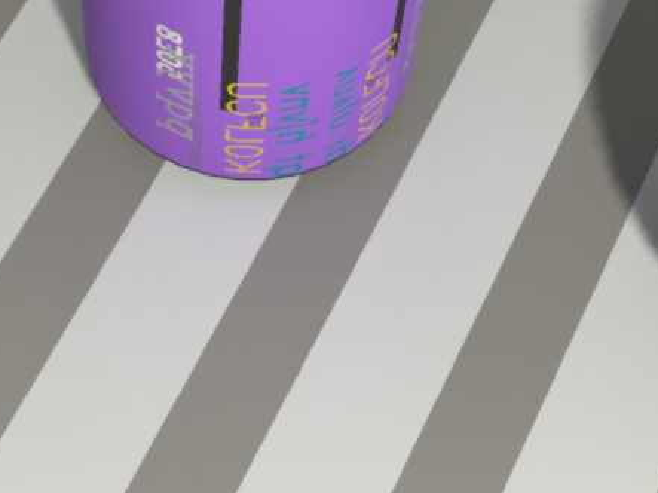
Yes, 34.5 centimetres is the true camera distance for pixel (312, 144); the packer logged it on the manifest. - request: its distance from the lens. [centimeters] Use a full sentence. The distance between the lens and pixel (312, 144) is 34.5 centimeters.
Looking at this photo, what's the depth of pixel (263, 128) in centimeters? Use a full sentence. The depth of pixel (263, 128) is 33.6 centimeters.
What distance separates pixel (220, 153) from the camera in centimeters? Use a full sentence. The range from the camera to pixel (220, 153) is 34.4 centimeters.
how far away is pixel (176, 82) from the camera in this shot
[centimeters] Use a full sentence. Pixel (176, 82) is at a depth of 32.7 centimeters.
